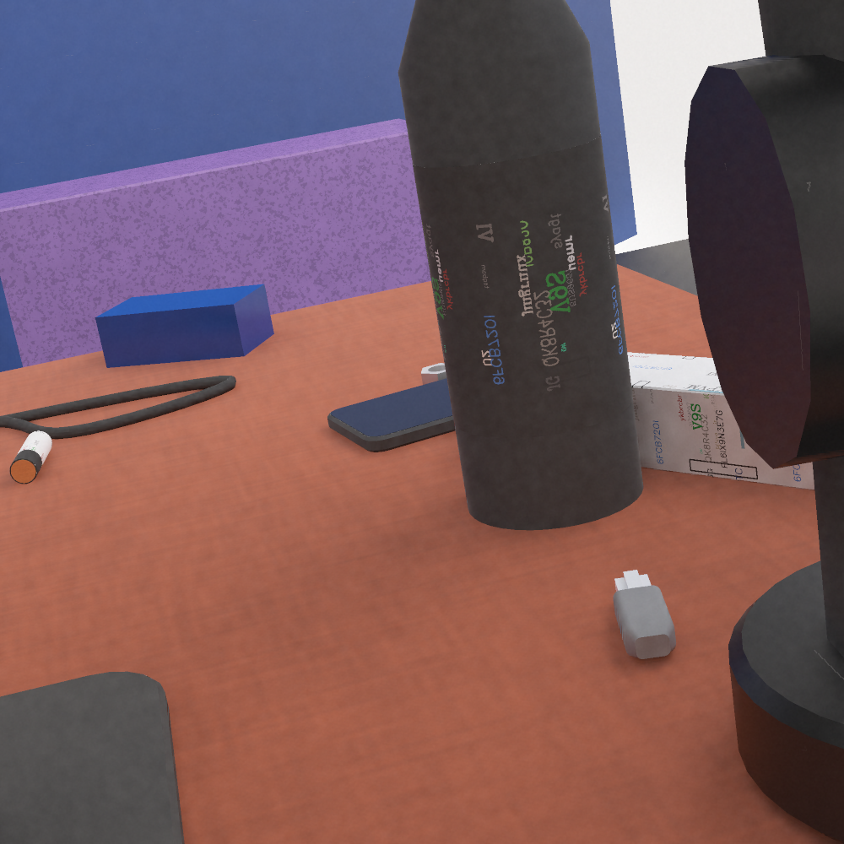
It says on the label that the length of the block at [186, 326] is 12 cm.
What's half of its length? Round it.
6 cm.
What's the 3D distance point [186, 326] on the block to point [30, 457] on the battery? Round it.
23 cm.
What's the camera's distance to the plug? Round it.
50 cm.
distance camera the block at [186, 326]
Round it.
100 cm.
